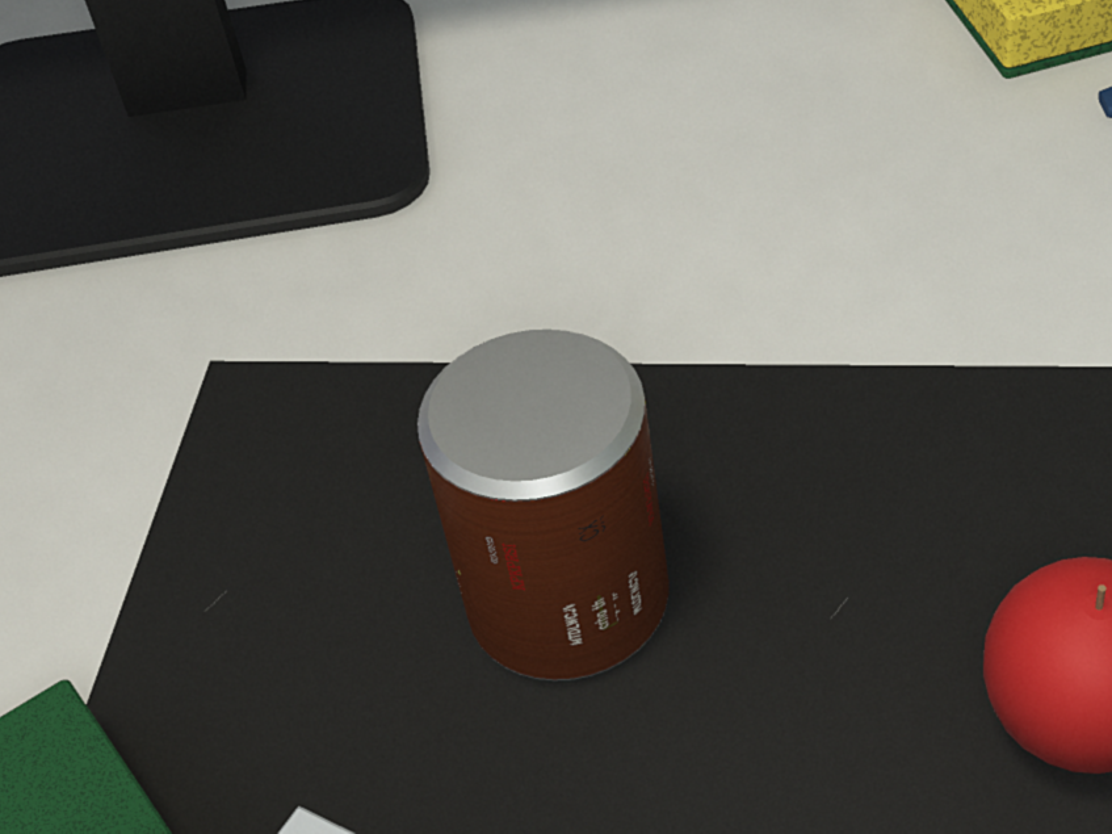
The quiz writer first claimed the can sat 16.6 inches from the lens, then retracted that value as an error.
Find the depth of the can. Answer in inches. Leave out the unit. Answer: 22.1
